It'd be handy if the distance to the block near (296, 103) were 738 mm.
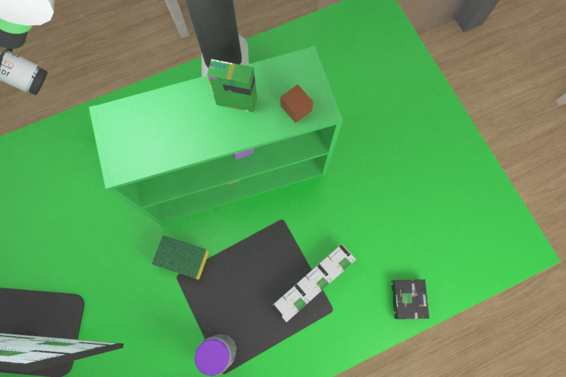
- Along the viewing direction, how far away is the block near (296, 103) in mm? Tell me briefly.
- Depth: 692 millimeters.
